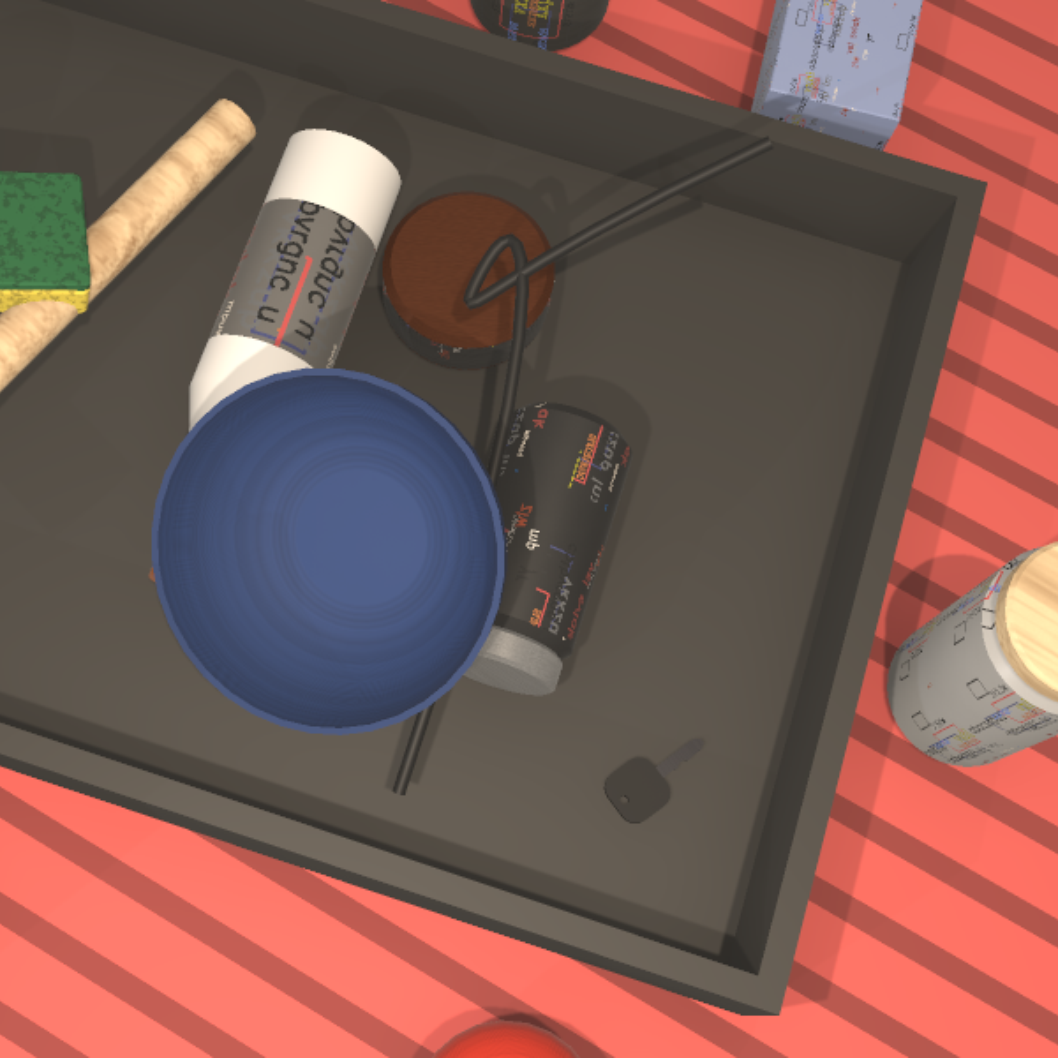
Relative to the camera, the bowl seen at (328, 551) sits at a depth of 718 mm.
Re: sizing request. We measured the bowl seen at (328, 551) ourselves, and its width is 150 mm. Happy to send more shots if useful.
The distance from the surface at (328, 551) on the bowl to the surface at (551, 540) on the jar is 100 mm.
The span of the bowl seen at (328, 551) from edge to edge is 150 mm.
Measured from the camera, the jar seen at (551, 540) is 699 mm away.
